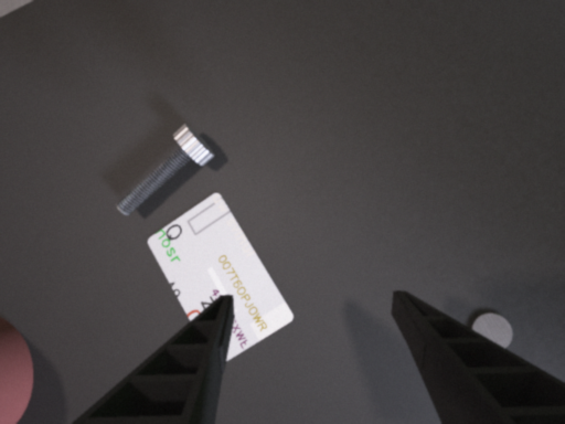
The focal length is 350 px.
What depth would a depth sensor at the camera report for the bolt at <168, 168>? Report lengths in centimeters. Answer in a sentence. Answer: Measured from the camera, the bolt at <168, 168> is 19.9 cm away.
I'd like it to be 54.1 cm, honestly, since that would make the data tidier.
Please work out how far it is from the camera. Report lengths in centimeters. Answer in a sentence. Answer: The distance from the camera to the bolt at <168, 168> is 19.9 cm.
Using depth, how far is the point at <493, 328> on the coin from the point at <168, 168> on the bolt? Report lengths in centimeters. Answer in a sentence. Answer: The direct distance between the point at <493, 328> on the coin and the point at <168, 168> on the bolt works out to 19.1 cm.
